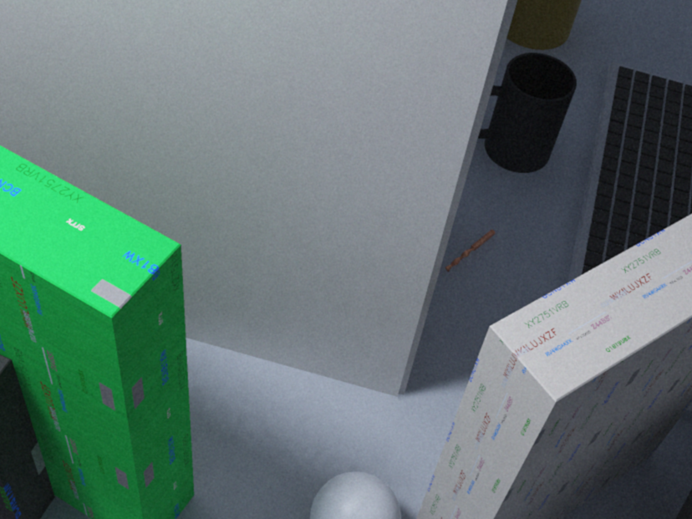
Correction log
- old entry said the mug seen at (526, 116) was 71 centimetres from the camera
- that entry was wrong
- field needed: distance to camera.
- 93.7 centimetres
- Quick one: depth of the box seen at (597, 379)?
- 51.3 centimetres
